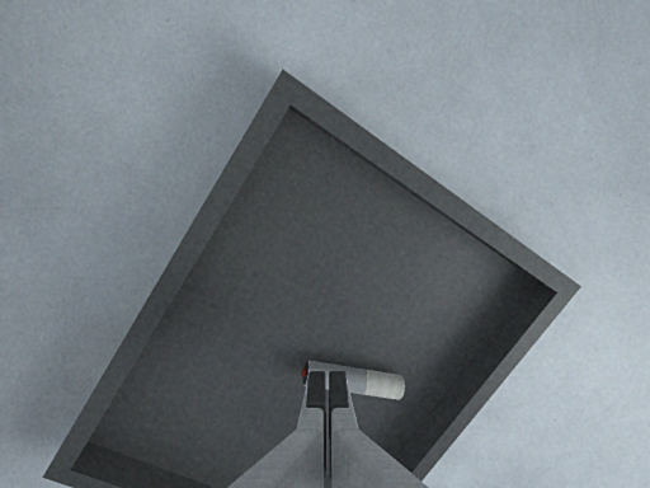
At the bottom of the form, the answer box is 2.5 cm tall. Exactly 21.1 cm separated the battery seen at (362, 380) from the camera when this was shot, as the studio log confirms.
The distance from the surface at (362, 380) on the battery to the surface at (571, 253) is 15 cm.
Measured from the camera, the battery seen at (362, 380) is 21.1 cm away.
